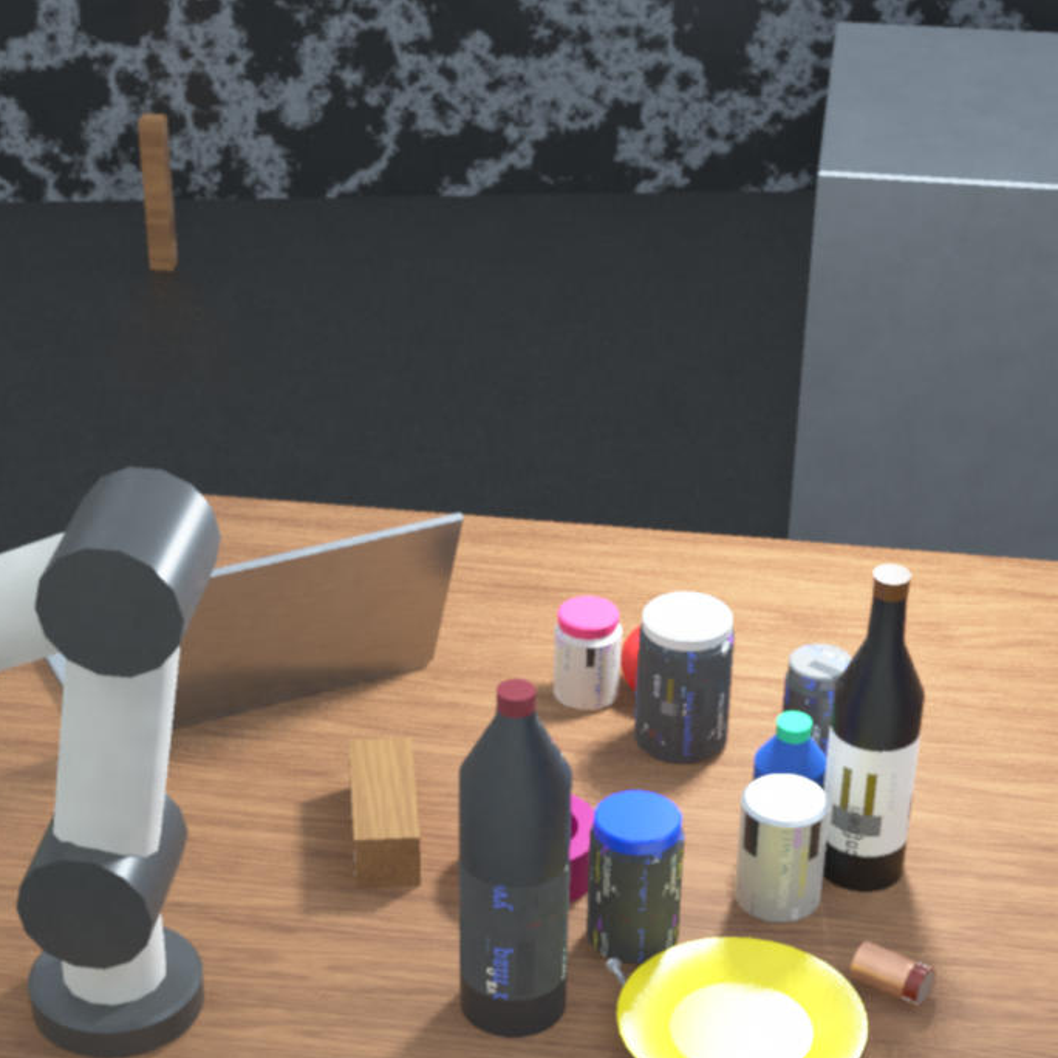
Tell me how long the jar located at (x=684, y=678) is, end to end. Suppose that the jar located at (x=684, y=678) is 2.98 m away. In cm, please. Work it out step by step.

Depth ≈ 298.0 cm (as stated)
Endpoints: (680, 763), (688, 593)
Span in pixels = sqrt((688 - 680)^2 + (763 - 593)^2) = 170 px
Focal length ≈ 2510 px
Real span = depth * span in pixels / focal length = 298.0 * 170 / 2510 = 20.2 cm
